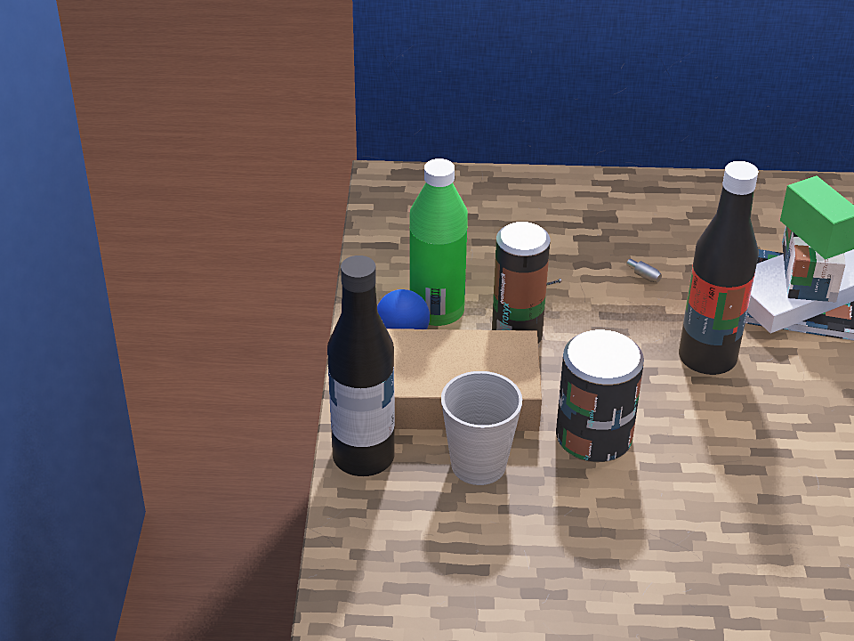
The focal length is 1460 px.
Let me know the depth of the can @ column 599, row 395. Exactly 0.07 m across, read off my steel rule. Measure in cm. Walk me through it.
Real span ≈ 7.0 cm (from the question)
Edges: (560, 391), (637, 400)
Apparent span = √((637 - 560)² + (400 - 391)²) = 78 px
Depth = focal length × real span / apparent span = 1460 × 7.0 / 78 = 131.0 cm
